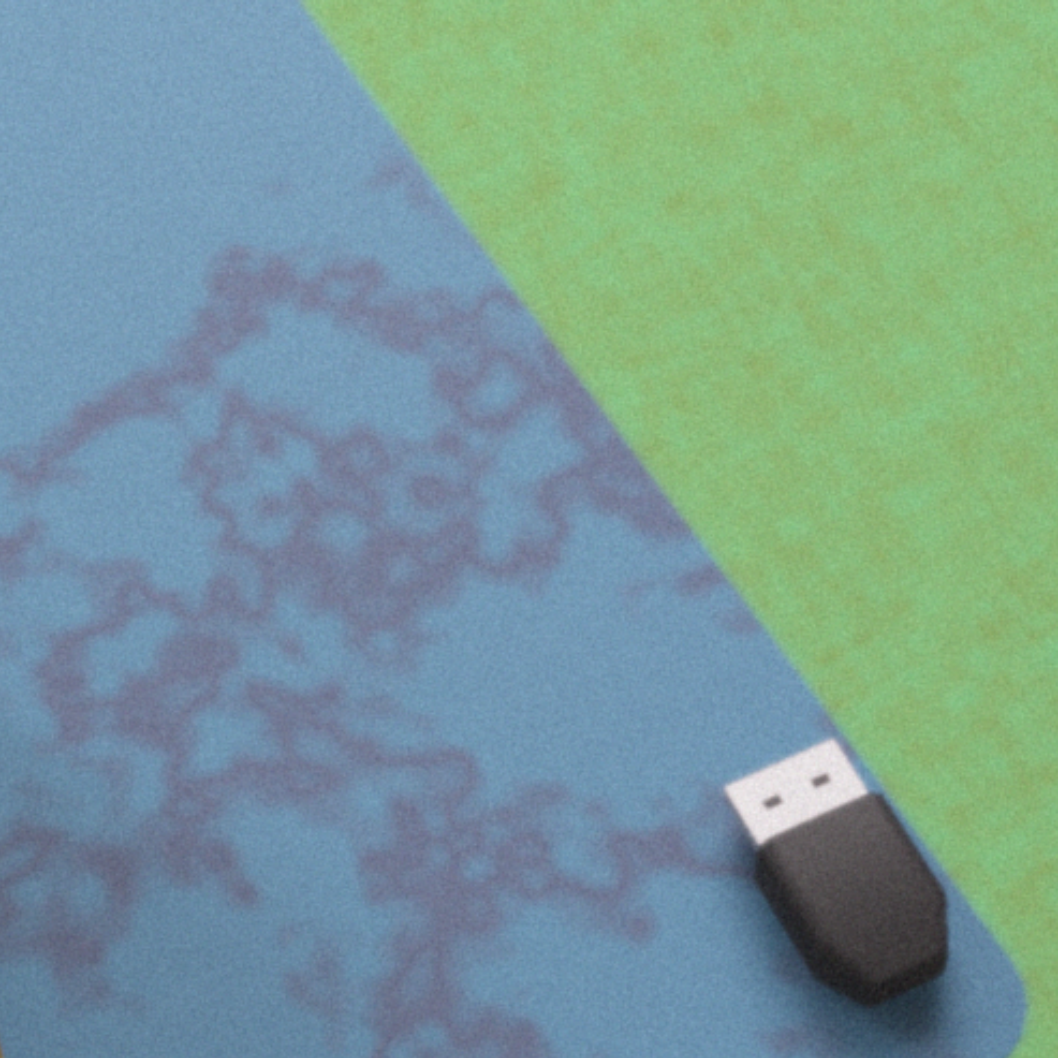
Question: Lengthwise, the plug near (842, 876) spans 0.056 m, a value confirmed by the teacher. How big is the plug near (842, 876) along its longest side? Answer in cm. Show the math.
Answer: Actual size ≈ 5.6 cm, as given
No estimate is needed, so the answer is 5.6 cm.
